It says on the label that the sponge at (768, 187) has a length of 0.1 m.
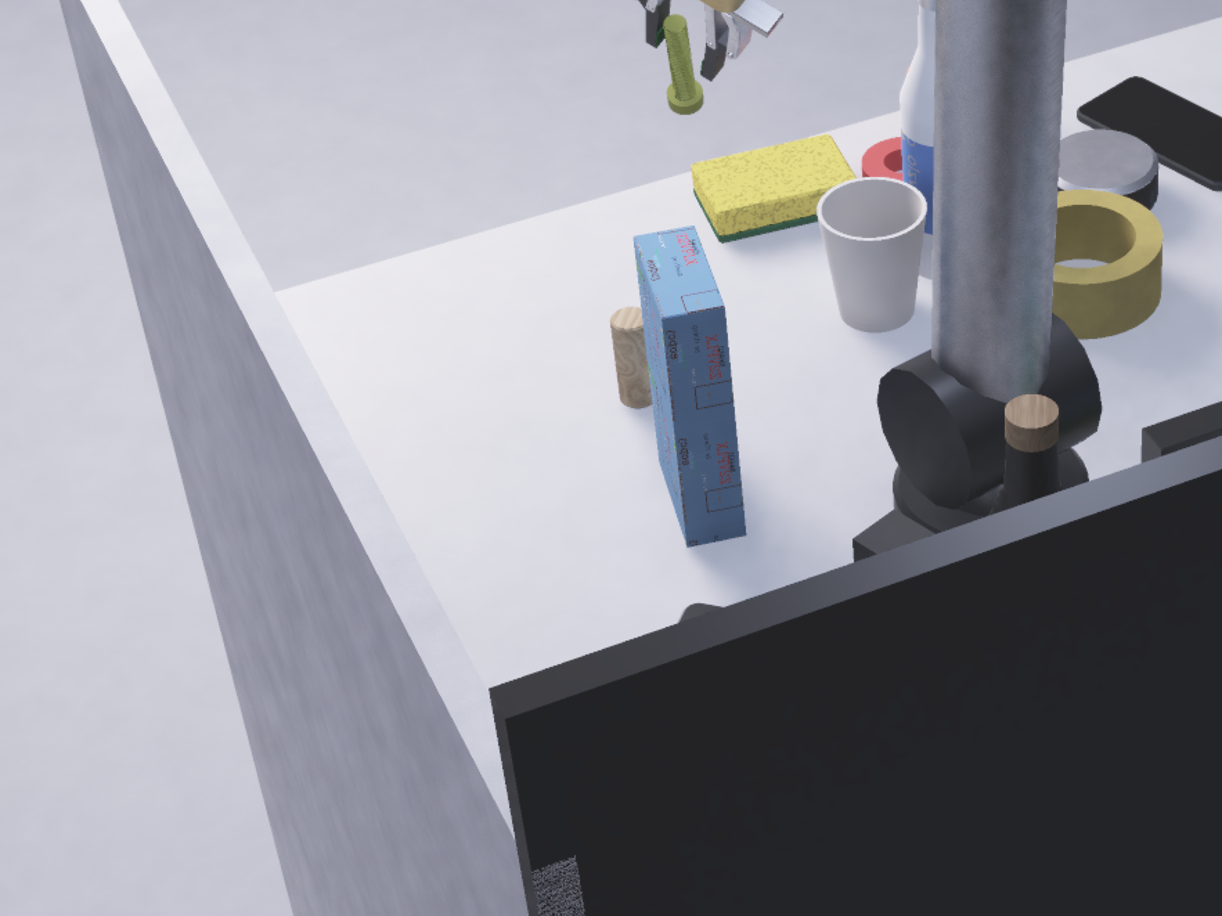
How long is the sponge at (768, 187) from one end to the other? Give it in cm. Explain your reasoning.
True size = 10.0 cm (as stated)
Answer: 10.0 cm
